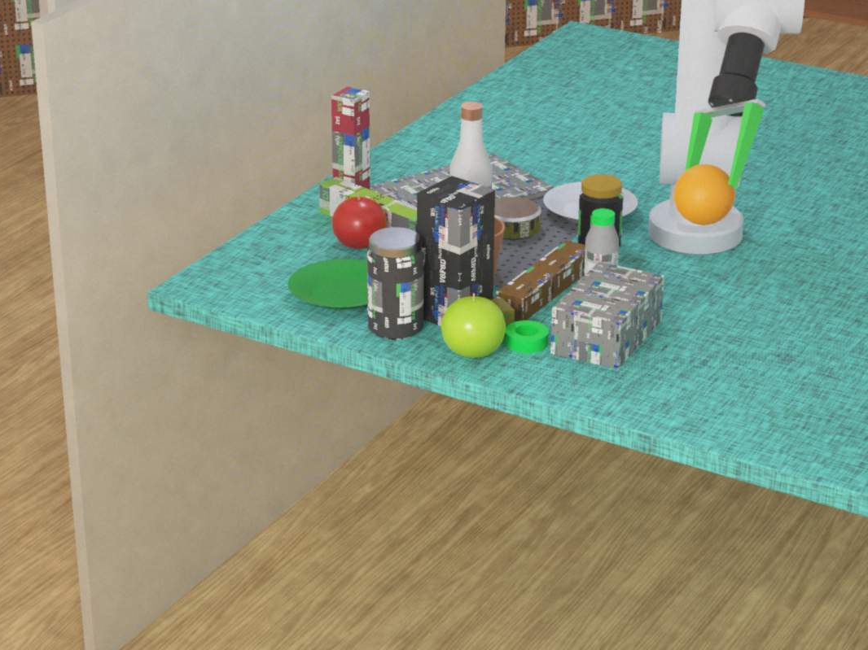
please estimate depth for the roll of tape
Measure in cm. about 286 centimeters
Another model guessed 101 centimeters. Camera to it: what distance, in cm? about 286 centimeters
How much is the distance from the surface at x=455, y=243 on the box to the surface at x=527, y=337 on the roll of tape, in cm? about 16 centimeters
